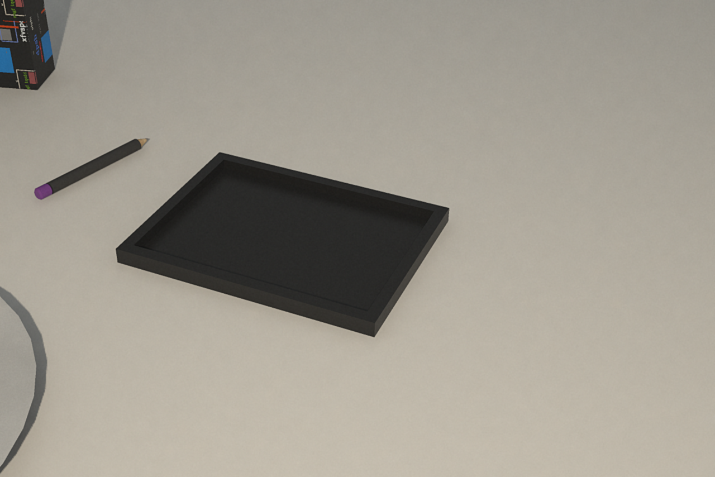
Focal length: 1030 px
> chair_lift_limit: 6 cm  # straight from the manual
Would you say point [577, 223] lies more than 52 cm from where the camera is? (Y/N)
Y
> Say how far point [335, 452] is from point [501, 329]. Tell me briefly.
That's roughly 13.1 cm.
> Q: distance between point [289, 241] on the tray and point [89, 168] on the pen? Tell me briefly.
Close to 15.8 cm.
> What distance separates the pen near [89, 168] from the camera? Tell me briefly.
Estimated at 69.1 cm.
